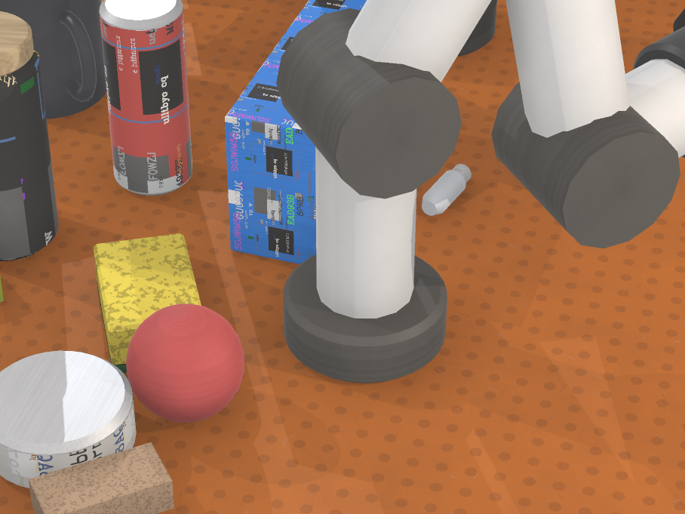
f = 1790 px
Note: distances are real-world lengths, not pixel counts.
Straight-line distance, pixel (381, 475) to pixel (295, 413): 0.07 m.
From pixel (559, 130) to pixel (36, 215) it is 0.346 m.
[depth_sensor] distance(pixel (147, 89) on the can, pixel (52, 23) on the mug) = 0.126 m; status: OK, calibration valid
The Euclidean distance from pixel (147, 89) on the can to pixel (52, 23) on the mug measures 0.126 m.
